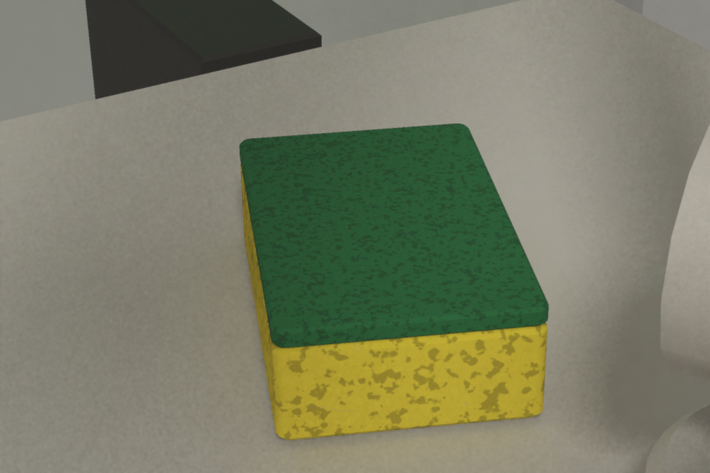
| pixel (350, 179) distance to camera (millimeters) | 495 |
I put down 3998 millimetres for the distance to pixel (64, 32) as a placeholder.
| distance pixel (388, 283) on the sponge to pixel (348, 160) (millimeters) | 74 |
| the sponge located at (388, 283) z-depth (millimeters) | 442 |
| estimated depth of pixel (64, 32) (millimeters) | 2572 |
